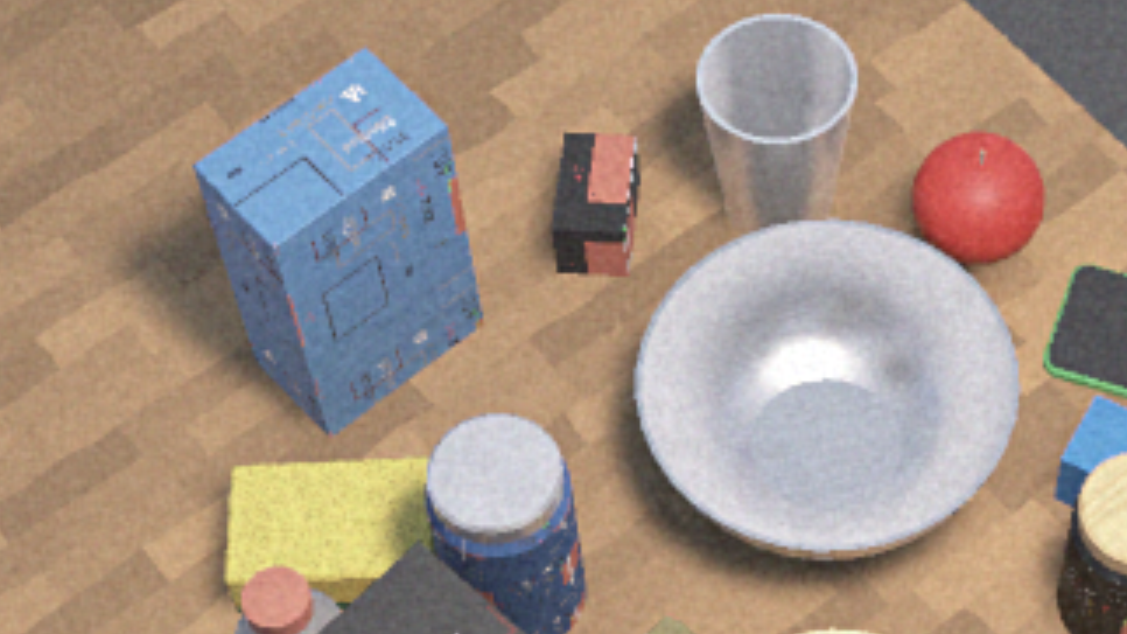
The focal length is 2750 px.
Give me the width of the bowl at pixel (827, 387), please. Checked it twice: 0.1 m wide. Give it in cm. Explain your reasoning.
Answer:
True size = 10.0 cm, as given
Answer: 10.0 cm
